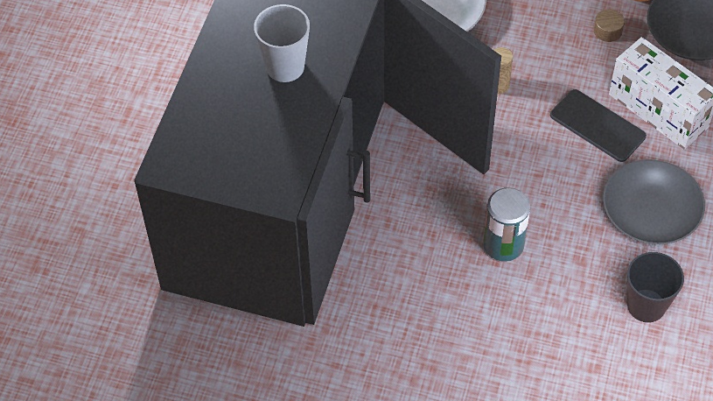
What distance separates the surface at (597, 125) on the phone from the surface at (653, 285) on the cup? ~0.32 m.
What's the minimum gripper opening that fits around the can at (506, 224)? ~0.06 m.
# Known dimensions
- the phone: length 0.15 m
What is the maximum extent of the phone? 0.15 m.
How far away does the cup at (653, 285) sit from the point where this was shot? ~2.35 m.
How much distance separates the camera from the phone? ~2.52 m.
